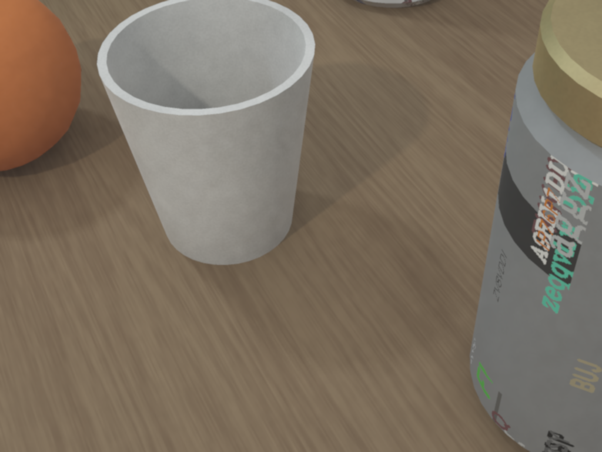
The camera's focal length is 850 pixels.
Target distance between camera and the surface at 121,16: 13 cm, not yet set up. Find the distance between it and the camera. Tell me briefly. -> 44.7 cm from the camera.
